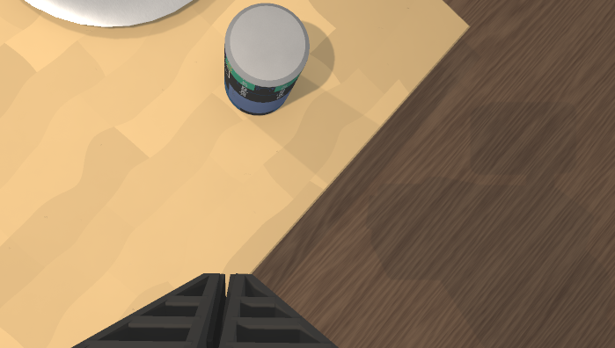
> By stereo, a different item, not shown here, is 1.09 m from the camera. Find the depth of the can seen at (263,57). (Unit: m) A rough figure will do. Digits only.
0.37
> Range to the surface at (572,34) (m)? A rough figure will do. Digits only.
1.49
